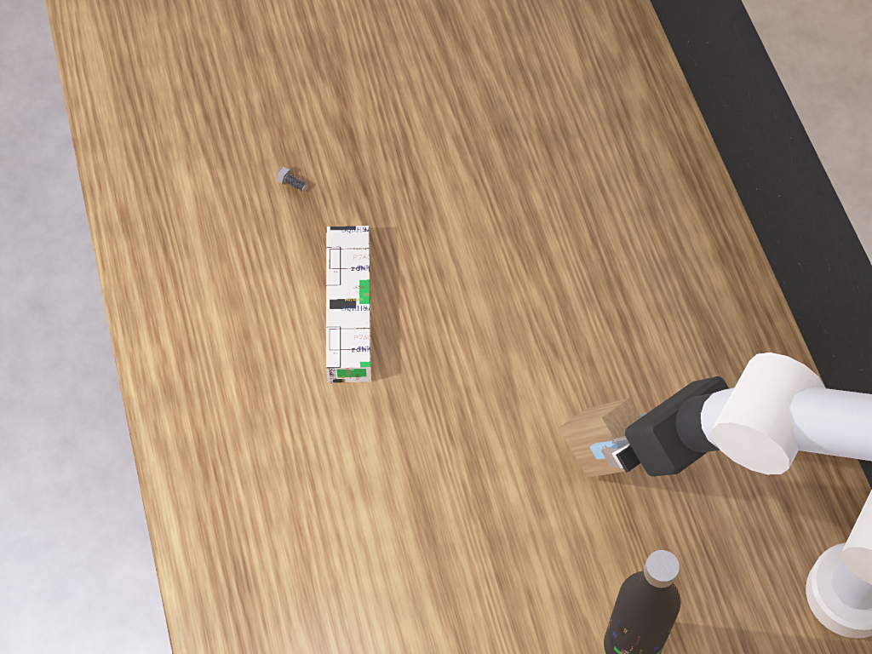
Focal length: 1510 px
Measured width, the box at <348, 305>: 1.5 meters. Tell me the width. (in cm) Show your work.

1.5 meters can't be right, so I'll go by the picture.
Depth ≈ 172.9 cm
Edges: (326, 304), (370, 304)
Apparent span = 370 - 326 = 44 px
Physical span = depth × apparent span / focal length = 172.9 × 44 / 1510 = 5.0 cm
